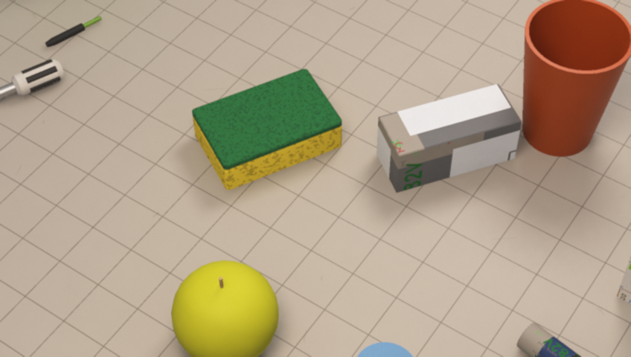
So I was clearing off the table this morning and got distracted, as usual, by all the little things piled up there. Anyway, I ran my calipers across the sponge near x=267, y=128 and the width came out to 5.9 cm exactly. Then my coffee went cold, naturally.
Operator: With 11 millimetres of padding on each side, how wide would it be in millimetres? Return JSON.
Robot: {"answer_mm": 81}
